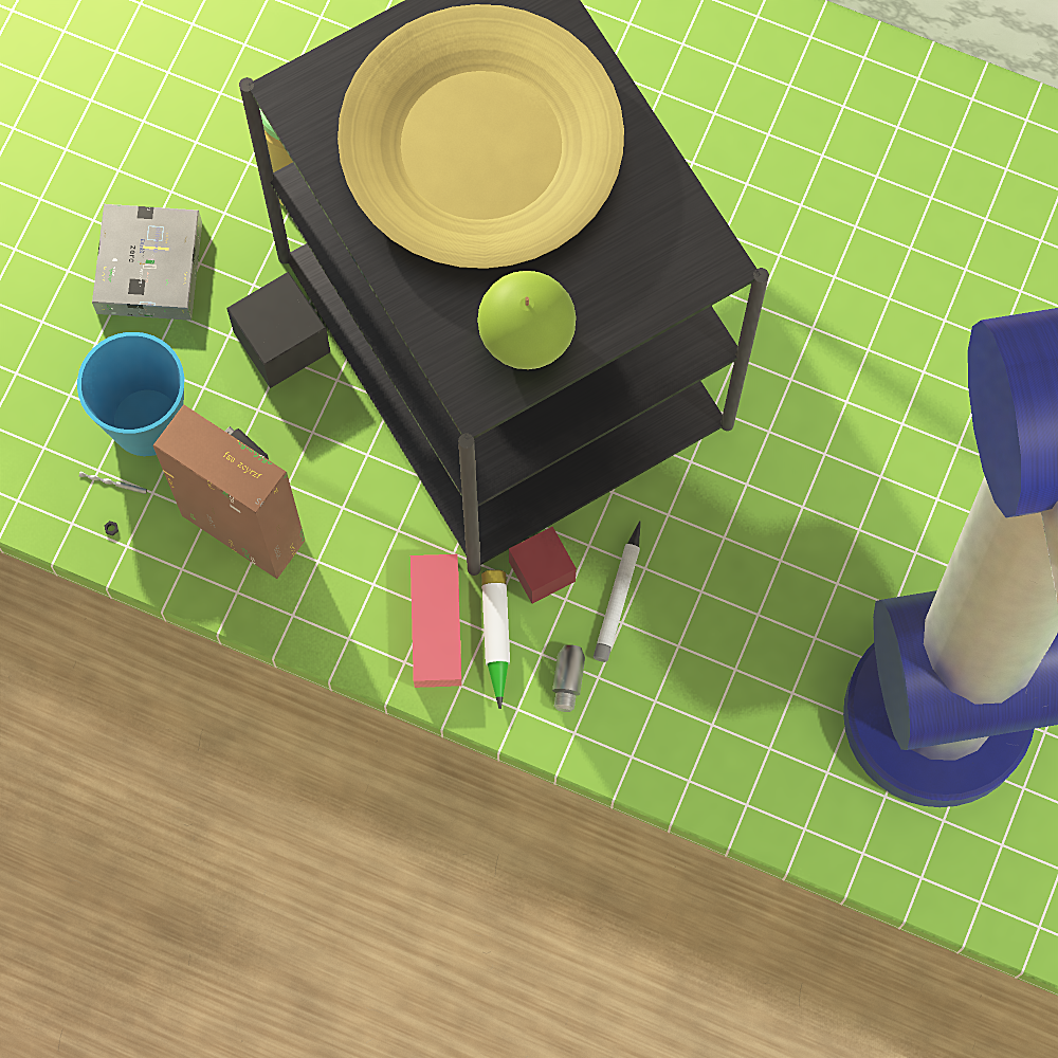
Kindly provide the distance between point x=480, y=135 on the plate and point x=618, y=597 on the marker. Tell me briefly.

I get 0.41 meters.

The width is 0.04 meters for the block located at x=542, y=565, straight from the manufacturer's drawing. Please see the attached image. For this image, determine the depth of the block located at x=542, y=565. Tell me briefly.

Depth: 2.01 meters.

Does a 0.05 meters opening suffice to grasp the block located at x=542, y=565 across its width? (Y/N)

Y

